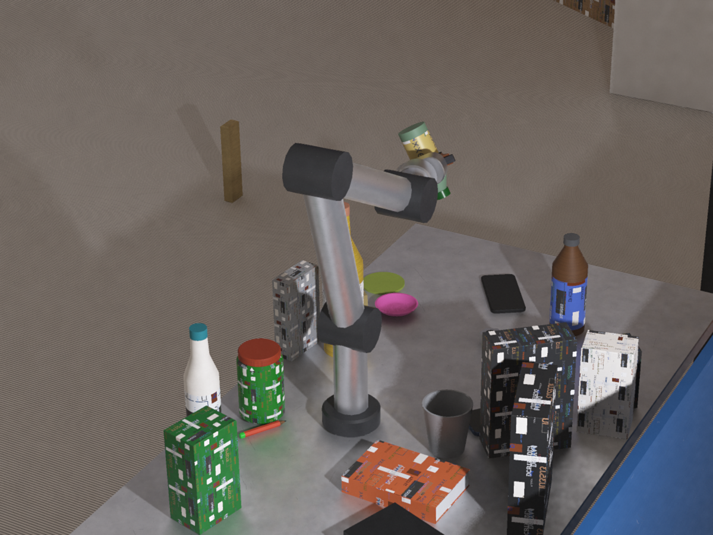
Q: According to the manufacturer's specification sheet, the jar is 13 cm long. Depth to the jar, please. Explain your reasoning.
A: Physical size ≈ 13.0 cm (as stated)
Edges: (258, 338), (262, 423)
Apparent size = sqrt((262 - 258)^2 + (423 - 338)^2) = 85 px
Focal length ≈ 1700 px
Distance = focal length * physical size / apparent size = 1700 * 13.0 / 85 = 260.0 cm
